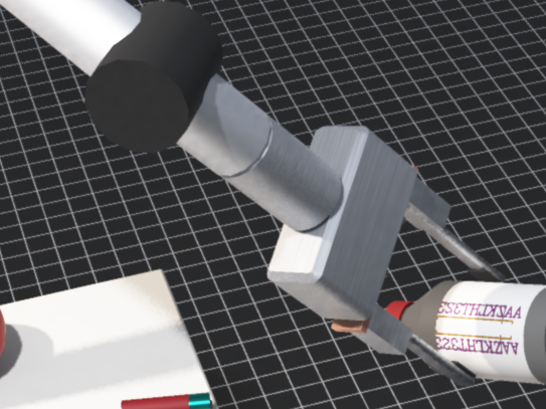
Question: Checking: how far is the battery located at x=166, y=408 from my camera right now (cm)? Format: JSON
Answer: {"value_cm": 145}

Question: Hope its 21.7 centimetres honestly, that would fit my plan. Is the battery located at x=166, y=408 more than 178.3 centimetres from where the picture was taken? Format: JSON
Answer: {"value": false}

